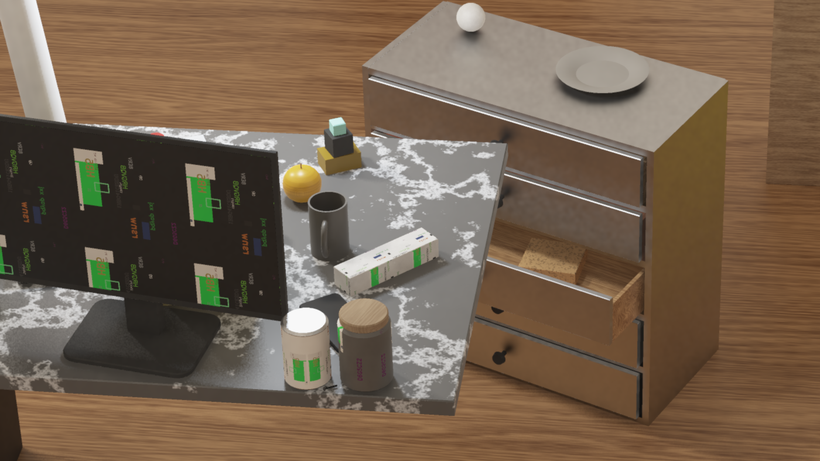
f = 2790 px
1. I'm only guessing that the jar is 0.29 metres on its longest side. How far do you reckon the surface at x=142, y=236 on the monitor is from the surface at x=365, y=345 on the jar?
0.39 metres
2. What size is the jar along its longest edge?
0.14 metres
